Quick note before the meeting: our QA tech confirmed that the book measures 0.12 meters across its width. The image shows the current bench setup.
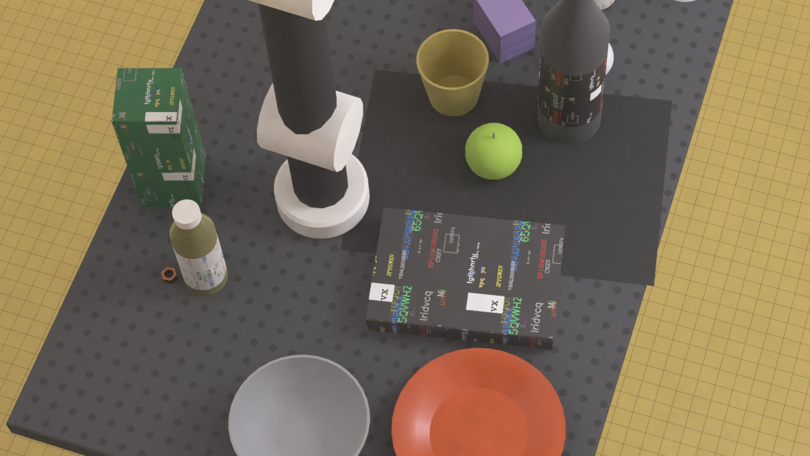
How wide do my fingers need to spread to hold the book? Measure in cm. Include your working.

Actual span ≈ 12.0 cm, as given
So the width is 12.0 cm.
